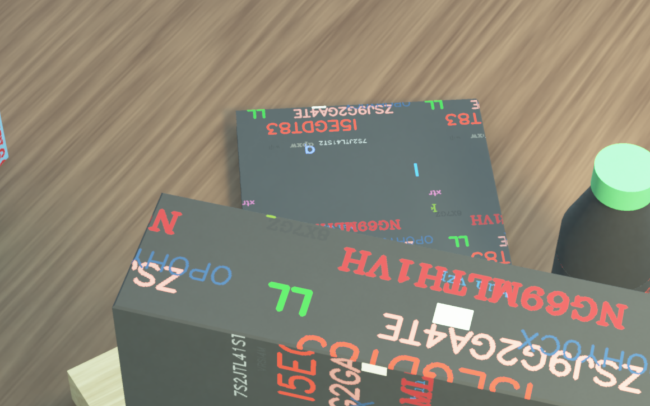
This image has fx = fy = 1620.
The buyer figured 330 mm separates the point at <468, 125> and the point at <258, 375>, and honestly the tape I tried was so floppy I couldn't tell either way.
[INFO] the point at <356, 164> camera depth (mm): 931
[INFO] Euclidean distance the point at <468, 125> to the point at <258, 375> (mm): 445
